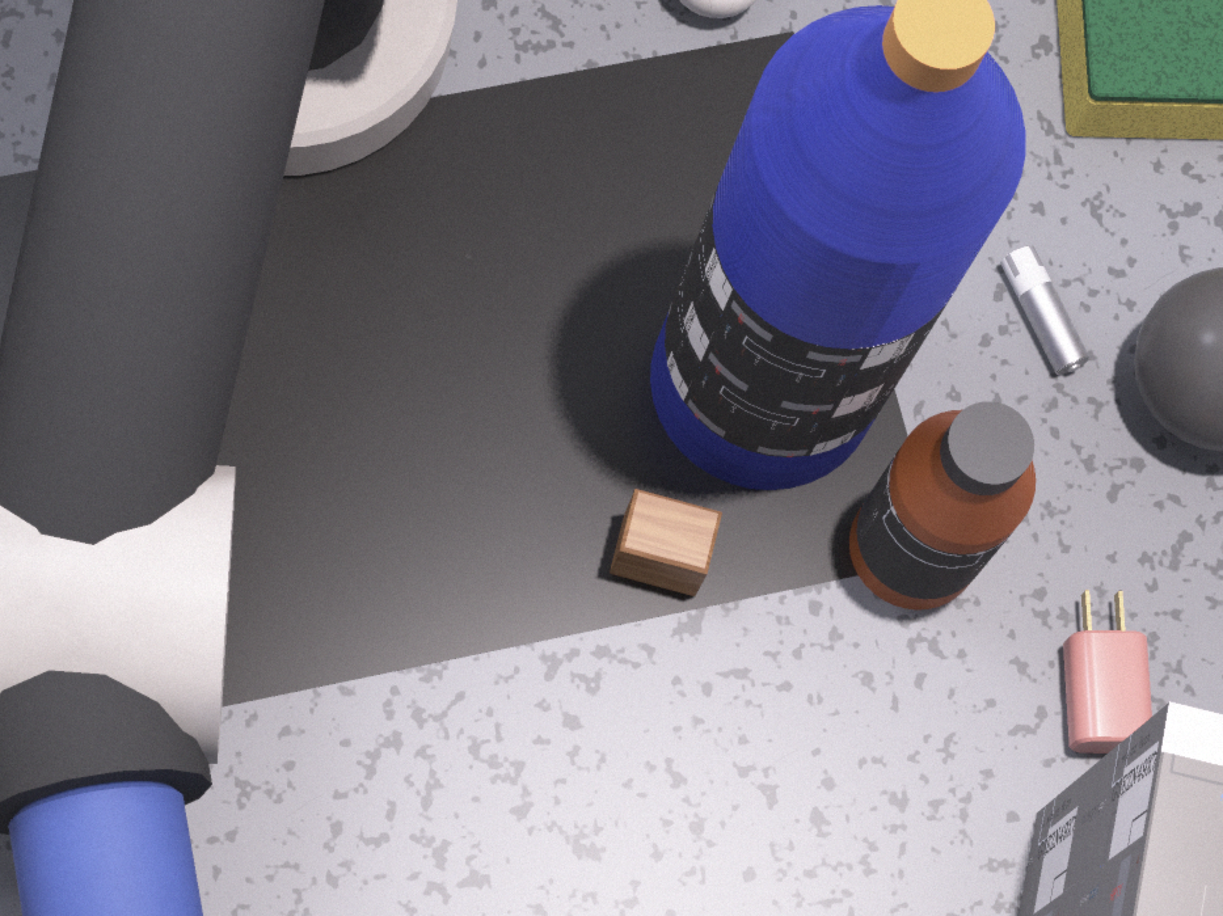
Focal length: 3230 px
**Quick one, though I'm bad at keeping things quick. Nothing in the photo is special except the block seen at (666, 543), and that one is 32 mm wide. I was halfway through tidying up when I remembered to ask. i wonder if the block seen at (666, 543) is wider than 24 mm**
yes

